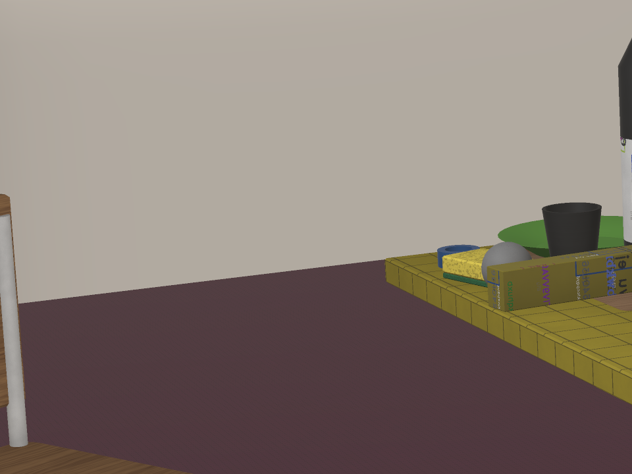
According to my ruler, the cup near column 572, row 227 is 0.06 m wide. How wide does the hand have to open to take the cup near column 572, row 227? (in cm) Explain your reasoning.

Actual span = 6.0 cm (as stated)
There's nothing to calculate: the width is 6.0 cm.
